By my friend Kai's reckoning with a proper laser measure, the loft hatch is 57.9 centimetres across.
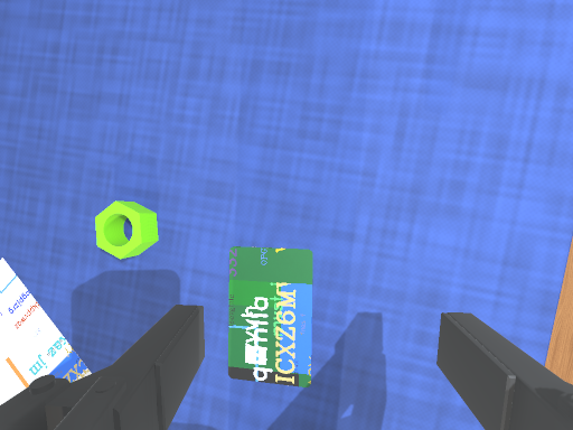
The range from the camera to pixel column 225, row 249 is 18.2 centimetres.
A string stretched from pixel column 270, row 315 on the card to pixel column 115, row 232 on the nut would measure 11.7 centimetres.
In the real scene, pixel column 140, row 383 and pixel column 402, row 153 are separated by 16 centimetres, point to point.
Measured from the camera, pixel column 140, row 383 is 7 centimetres away.
